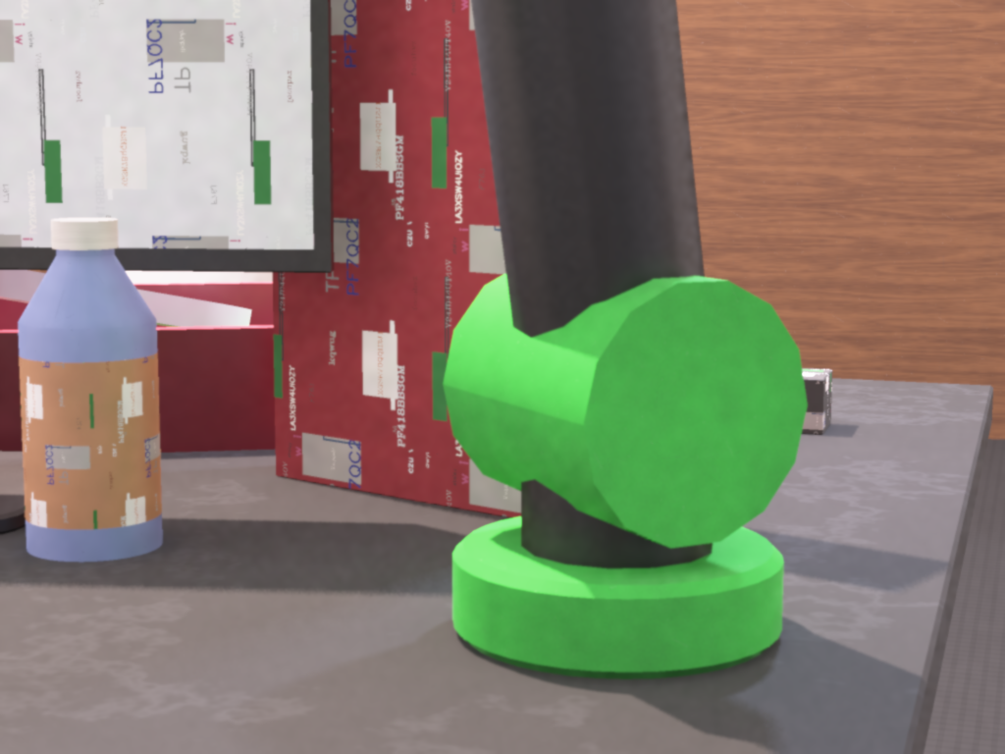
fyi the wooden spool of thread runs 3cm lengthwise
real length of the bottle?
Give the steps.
Distance ≈ 79.4 cm
Opposite edges: (84, 218), (94, 561)
Size in pixels = √((94 − 84)² + (561 − 218)²) = 343 px
Focal length ≈ 1740 px
Actual size = distance × size in pixels / focal length = 79.4 × 343 / 1740 = 15.7 cm
